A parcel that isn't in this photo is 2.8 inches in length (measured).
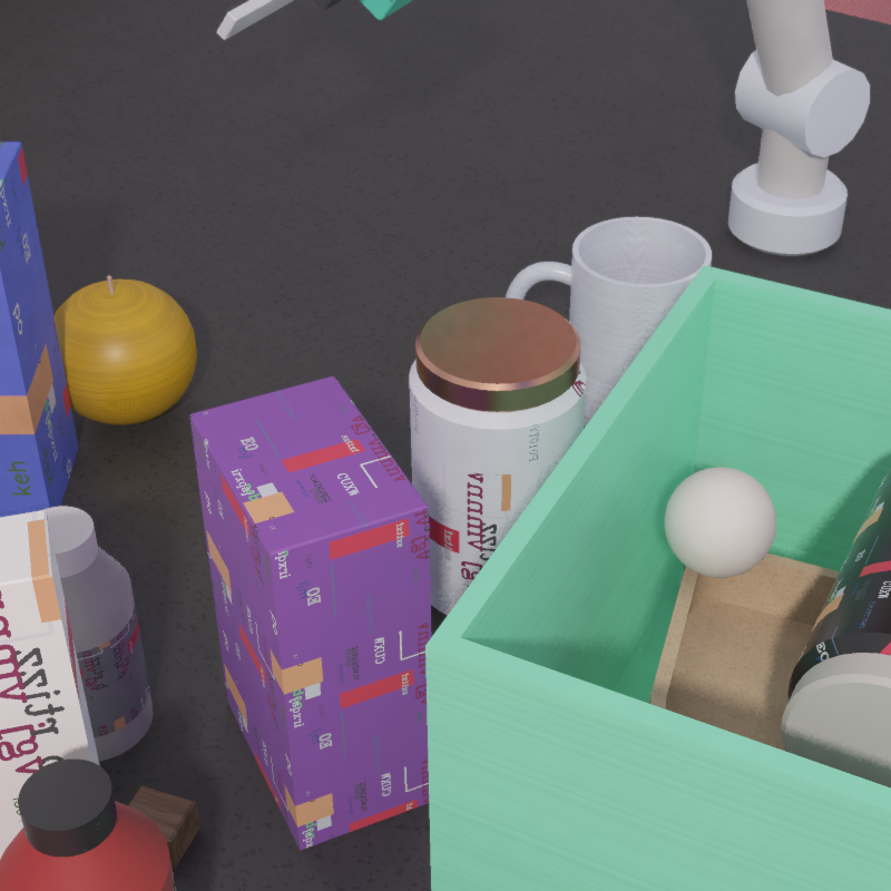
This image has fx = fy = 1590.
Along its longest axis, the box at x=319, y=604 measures 7.3 inches.
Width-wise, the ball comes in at 1.6 inches.
